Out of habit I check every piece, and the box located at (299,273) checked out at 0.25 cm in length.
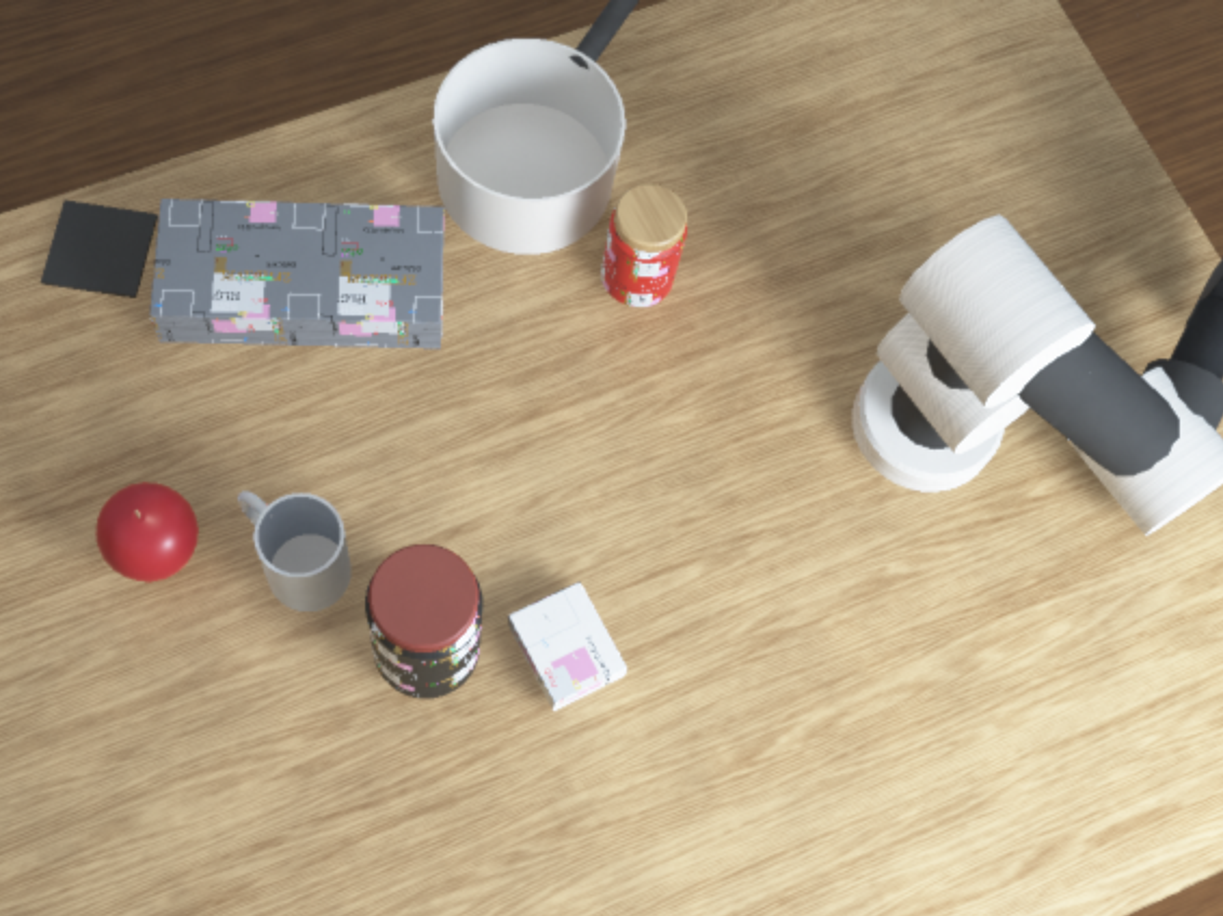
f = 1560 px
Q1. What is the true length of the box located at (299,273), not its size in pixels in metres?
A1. That 0.25 cm doesn't fit this picture. I'd estimate 0.25 metres.

